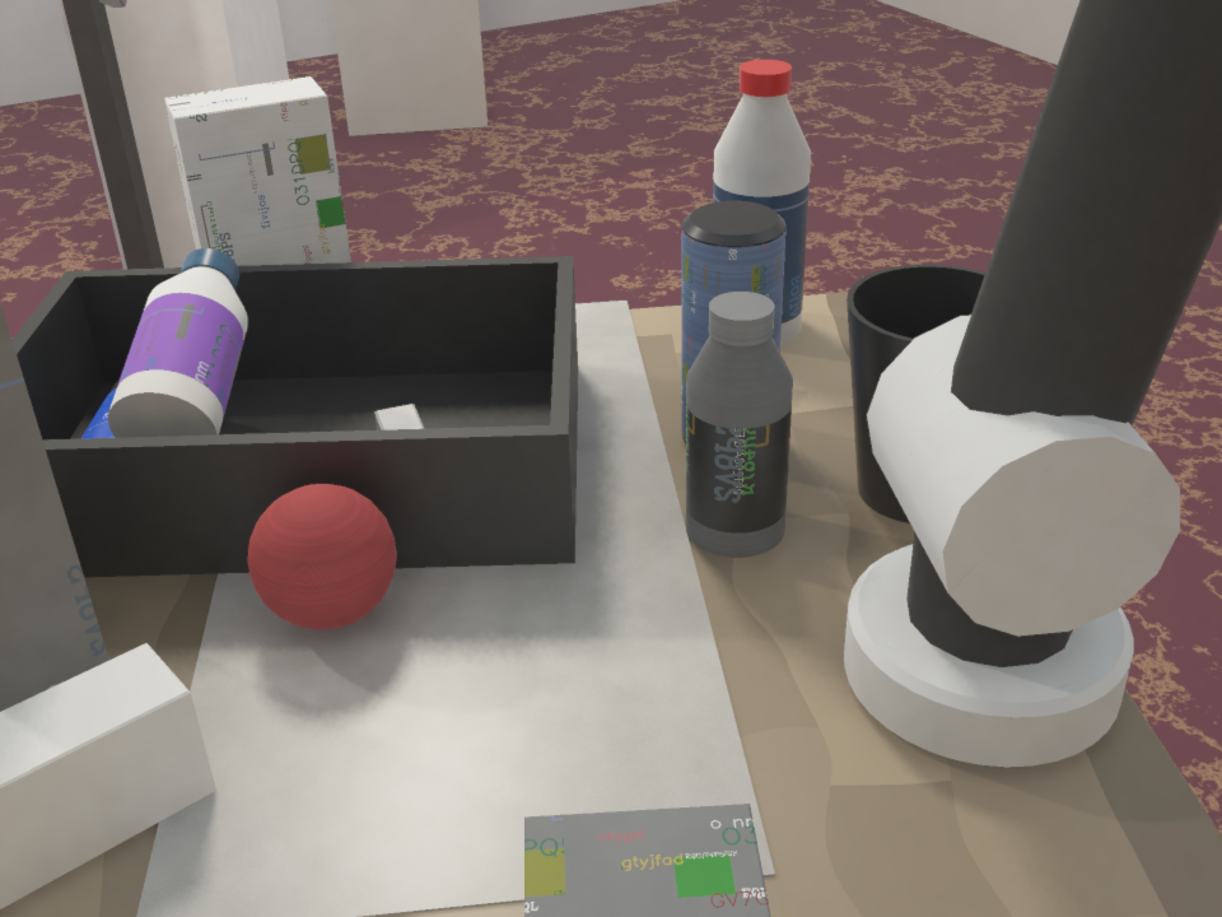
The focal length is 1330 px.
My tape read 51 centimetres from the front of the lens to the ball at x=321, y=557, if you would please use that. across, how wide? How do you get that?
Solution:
Depth = 51.0 cm (given)
Edge pixels: (270, 609), (373, 505)
Apparent size = sqrt((373 - 270)^2 + (609 - 505)^2) = 146 px
Physical size = depth * apparent size / focal length = 51.0 * 146 / 1330 = 5.6 cm
